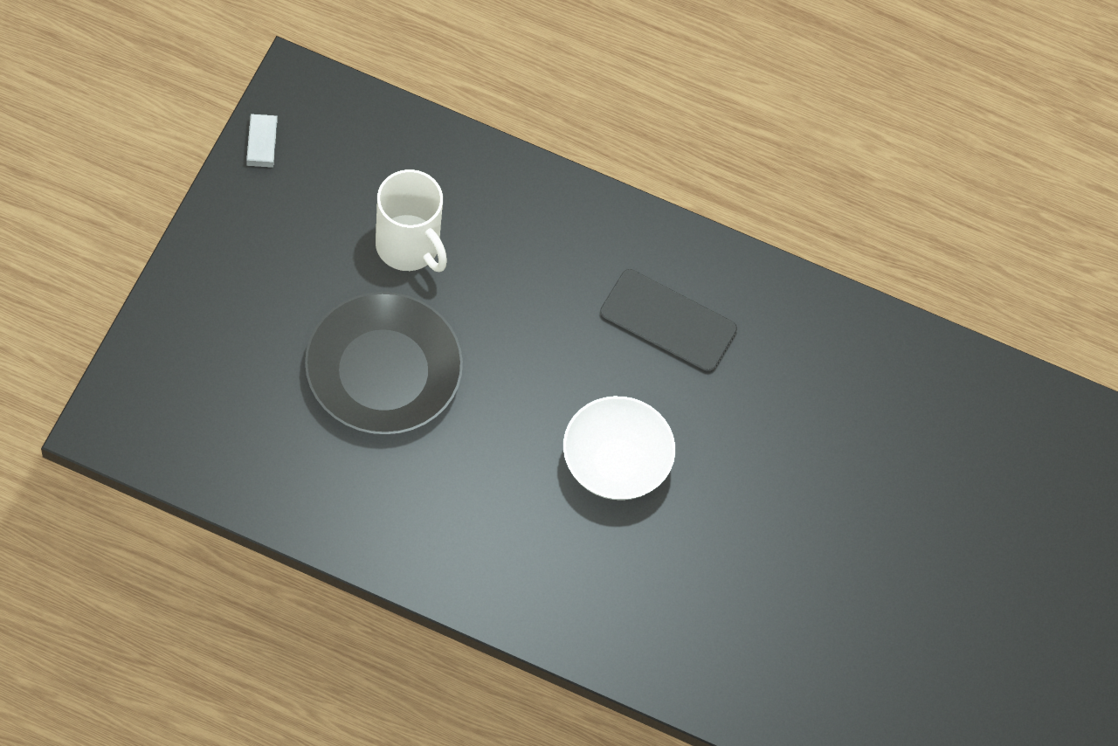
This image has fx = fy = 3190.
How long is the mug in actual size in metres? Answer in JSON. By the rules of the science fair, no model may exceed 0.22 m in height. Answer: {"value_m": 0.13}
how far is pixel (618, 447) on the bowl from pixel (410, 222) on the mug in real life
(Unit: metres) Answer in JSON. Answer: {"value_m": 0.39}
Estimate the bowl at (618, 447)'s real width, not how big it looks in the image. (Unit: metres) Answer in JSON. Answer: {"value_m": 0.13}
